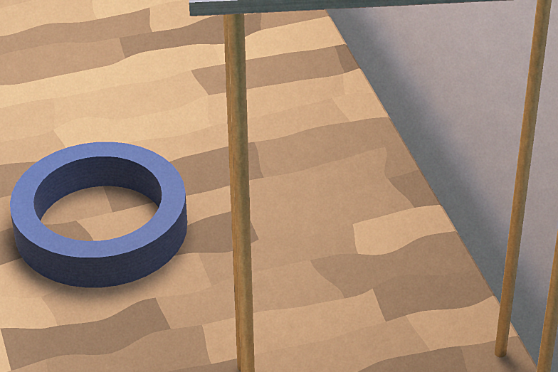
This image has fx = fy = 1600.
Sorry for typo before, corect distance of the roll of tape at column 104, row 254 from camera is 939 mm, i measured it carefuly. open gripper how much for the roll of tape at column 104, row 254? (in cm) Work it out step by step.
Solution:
Distance ~ 93.9 cm (as stated)
Opposite edges: (12, 224), (186, 204)
Apparent size = sqrt((186 - 12)**2 + (224 - 204)**2) = 175 px
Real size = distance * apparent size / focal length = 93.9 * 175 / 1600 = 10.3 cm
